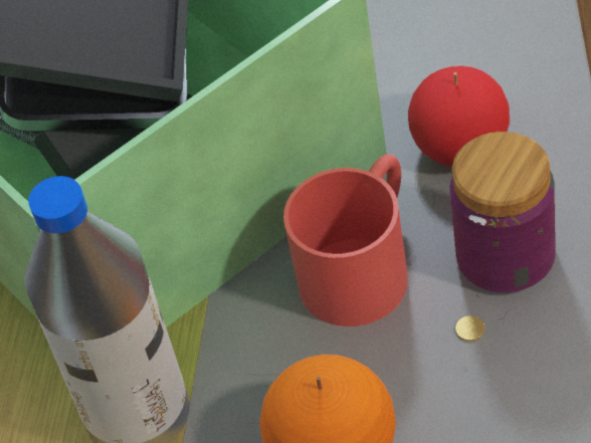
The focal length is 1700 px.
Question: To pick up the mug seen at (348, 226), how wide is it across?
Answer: My estimate is 7.3 centimeters.

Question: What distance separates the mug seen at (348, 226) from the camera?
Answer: It's 115.2 centimeters away.

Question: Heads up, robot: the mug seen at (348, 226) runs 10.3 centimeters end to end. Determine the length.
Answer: 10.3 centimeters end to end.

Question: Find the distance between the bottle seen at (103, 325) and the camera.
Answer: That's 96.7 centimeters.

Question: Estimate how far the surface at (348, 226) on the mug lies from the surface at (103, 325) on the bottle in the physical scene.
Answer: I get 23.9 centimeters.

